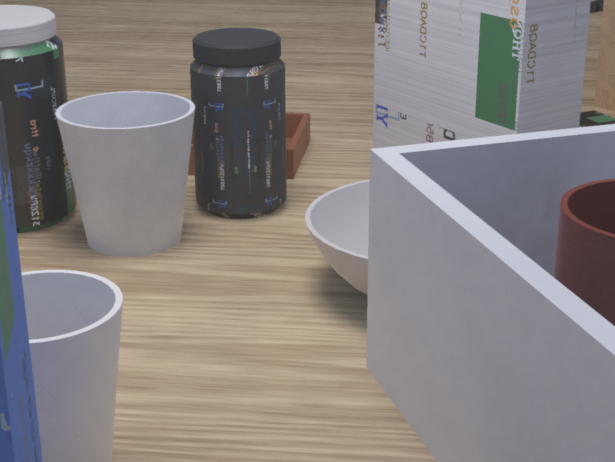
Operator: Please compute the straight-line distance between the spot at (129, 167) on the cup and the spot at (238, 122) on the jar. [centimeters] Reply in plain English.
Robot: Somewhere around 9.4cm.
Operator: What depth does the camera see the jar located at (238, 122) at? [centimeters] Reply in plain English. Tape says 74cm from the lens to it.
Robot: The camera is 74cm from the jar located at (238, 122).
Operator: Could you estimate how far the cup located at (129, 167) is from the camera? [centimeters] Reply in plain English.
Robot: 68.1cm from the camera.
